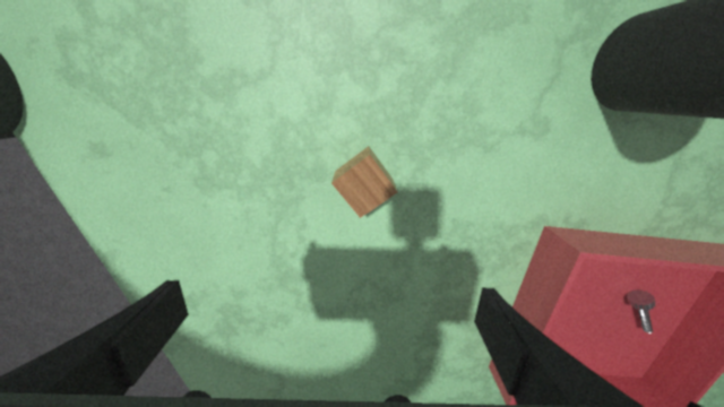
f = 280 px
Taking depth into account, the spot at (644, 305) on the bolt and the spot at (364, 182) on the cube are 11.5 inches apart.
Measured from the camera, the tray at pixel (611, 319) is 11.5 inches away.
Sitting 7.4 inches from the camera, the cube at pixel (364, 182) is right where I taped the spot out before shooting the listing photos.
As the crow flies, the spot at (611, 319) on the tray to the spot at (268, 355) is 13.7 inches.
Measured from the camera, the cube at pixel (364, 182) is 7.4 inches away.
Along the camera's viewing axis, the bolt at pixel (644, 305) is 9.6 inches out.
